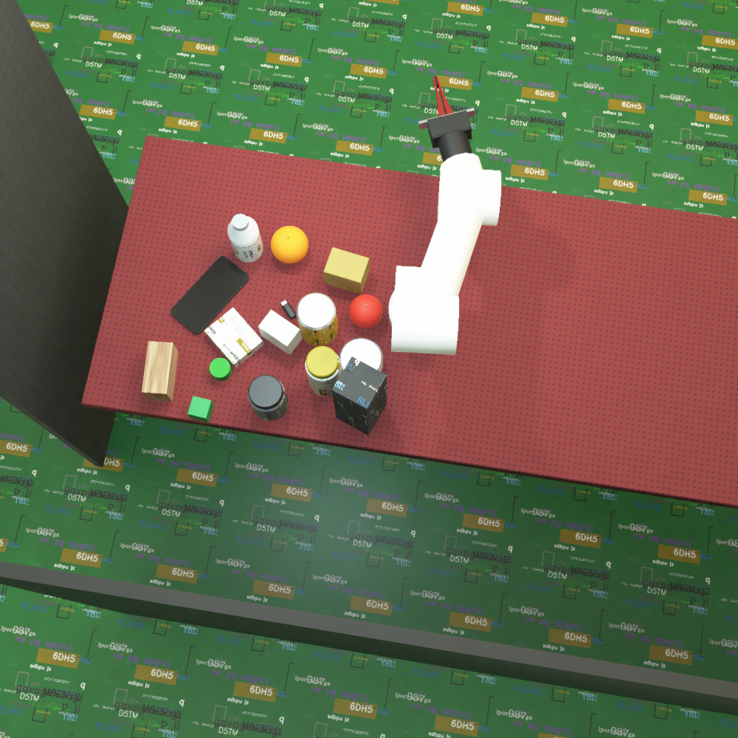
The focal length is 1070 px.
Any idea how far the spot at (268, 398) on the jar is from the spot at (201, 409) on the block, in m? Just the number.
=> 0.15
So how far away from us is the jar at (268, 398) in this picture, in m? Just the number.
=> 1.95
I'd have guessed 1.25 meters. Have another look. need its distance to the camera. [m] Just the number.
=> 1.95
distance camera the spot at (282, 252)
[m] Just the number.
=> 2.07
